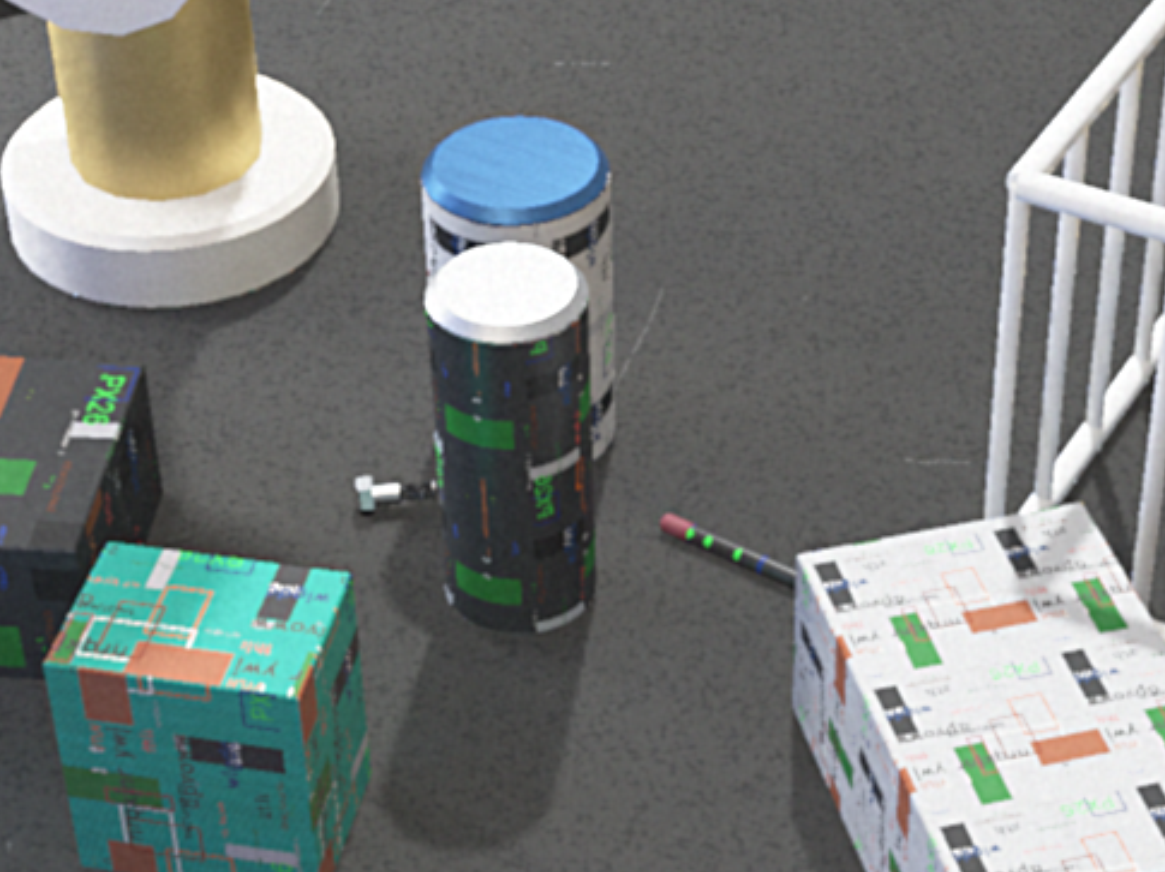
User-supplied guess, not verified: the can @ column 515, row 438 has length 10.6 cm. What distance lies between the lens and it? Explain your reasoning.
Actual size ≈ 13.9 cm
Opposite edges: (504, 245), (523, 636)
Apparent size = sqrt((523 - 504)^2 + (636 - 245)^2) = 391 px
Focal length ≈ 3050 px
Depth = focal length * actual size / apparent size = 3050 * 13.9 / 391 = 108.4 cm
